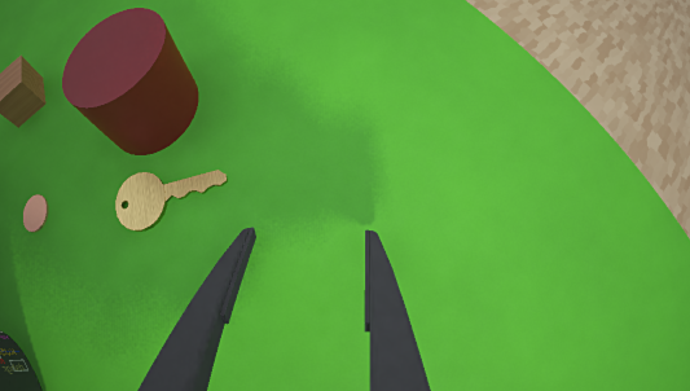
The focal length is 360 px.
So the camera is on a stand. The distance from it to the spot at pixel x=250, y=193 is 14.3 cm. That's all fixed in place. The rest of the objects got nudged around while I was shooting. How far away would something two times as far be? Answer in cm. Going by the figure you gave, it's 28.6 cm.
